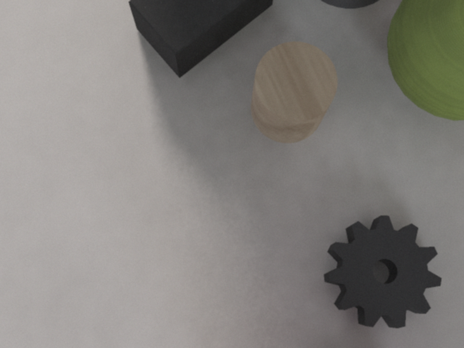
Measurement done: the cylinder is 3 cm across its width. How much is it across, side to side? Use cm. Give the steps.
Actual span ~ 3.0 cm (as stated)
No estimate is needed, so the answer is 3.0 cm.
